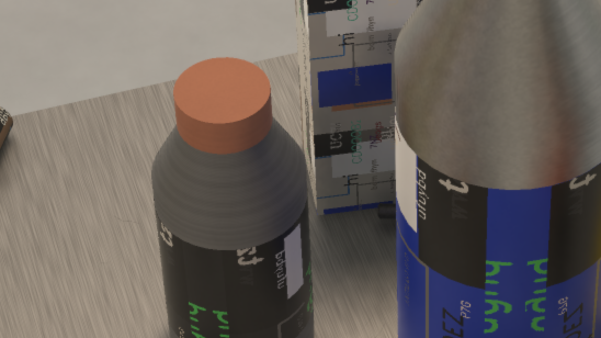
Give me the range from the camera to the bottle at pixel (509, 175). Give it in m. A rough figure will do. 0.69
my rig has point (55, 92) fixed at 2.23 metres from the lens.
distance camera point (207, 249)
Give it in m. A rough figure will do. 0.73
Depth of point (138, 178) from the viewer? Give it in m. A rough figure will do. 0.85
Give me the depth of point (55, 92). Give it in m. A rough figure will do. 2.23
